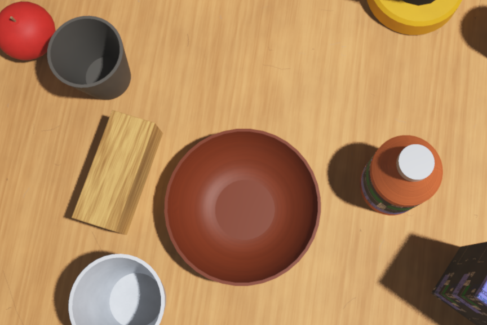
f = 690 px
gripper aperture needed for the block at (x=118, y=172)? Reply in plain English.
Looks like 0.056 meters.
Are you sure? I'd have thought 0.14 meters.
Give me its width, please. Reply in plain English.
Approximately 0.056 meters.
